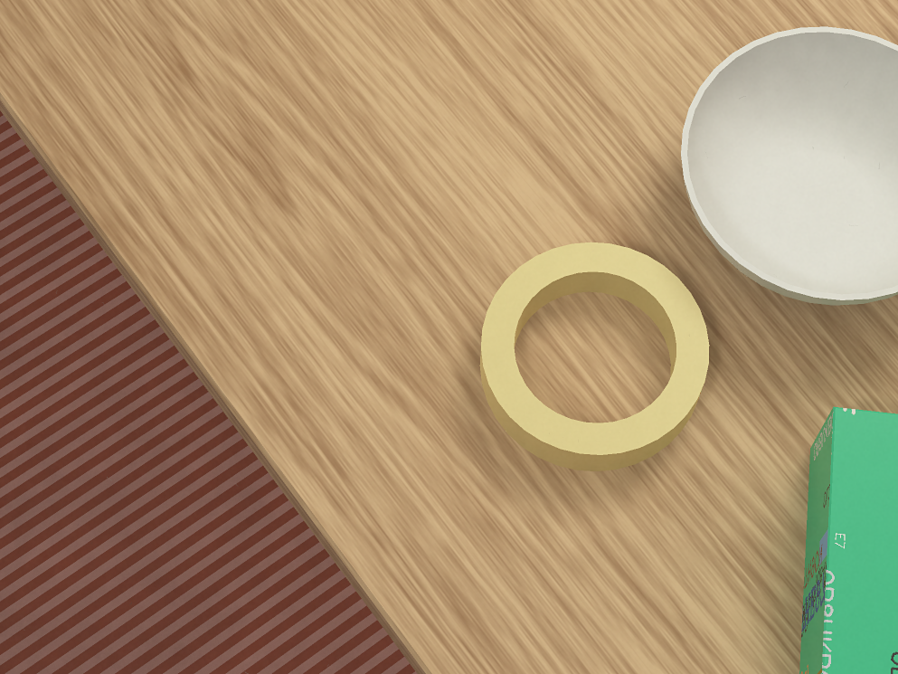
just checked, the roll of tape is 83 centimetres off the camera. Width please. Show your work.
Distance = 83.0 cm, as given
Edge pixels: (480, 356), (708, 356)
Size in the image = 708 − 480 = 228 px
Focal length ≈ 1900 px
Actual size = distance × size in the image ÷ focal length = 83.0 × 228 ÷ 1900 = 10.0 cm
